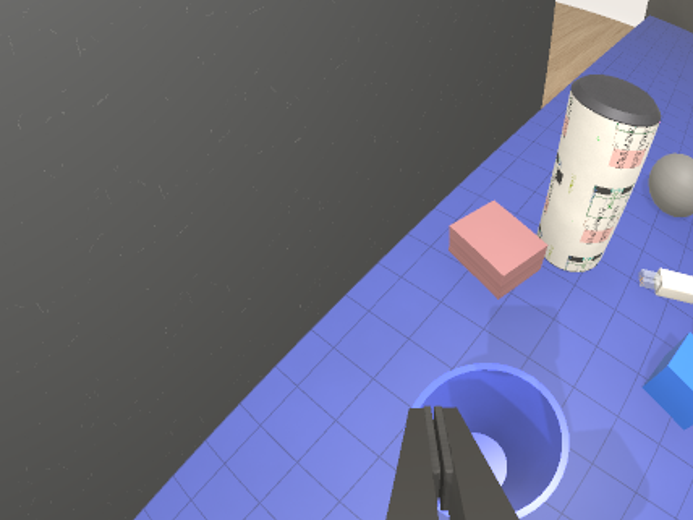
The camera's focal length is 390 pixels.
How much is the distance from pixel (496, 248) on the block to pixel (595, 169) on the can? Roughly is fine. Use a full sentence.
The straight-line distance between pixel (496, 248) on the block and pixel (595, 169) on the can is 0.08 m.

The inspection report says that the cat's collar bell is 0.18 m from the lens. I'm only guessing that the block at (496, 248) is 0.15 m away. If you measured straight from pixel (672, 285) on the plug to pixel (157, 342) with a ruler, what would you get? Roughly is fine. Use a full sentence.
The straight-line distance between pixel (672, 285) on the plug and pixel (157, 342) is 0.58 m.

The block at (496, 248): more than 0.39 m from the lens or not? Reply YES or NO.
NO

